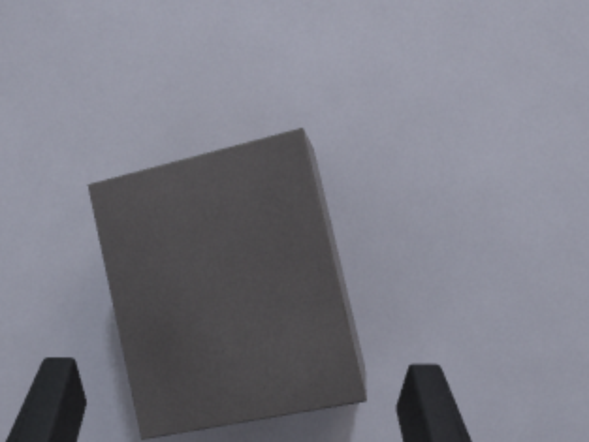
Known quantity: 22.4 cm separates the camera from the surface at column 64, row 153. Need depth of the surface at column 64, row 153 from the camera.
22.4 cm
